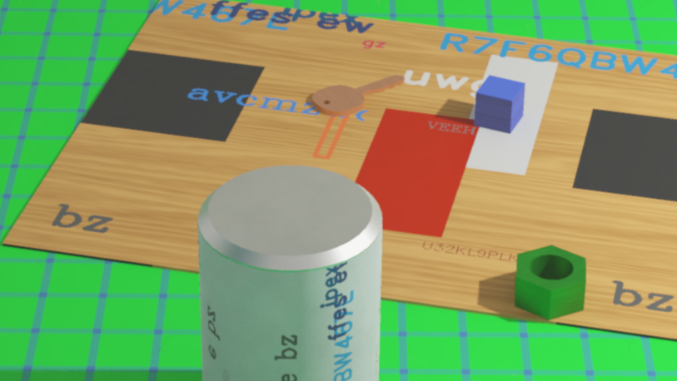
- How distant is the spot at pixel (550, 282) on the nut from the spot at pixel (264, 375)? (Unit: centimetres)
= 17.4
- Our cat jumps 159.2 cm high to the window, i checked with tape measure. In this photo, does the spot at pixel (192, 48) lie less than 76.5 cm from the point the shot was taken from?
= nope
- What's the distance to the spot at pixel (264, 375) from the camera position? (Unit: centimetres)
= 87.3
